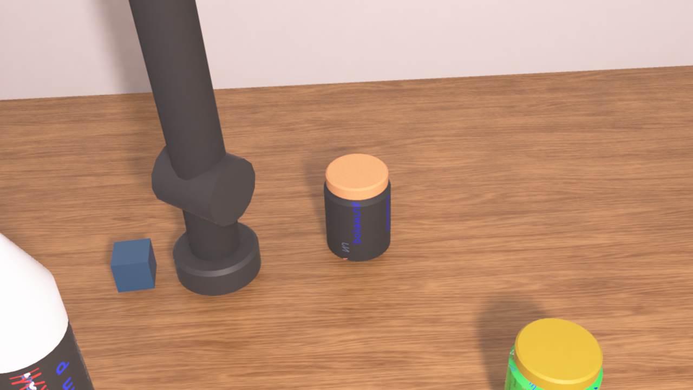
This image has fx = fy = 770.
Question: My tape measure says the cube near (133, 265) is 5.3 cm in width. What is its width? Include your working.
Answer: Real span ≈ 5.3 cm (your figure)
No estimate is needed, so the answer is 5.3 cm.
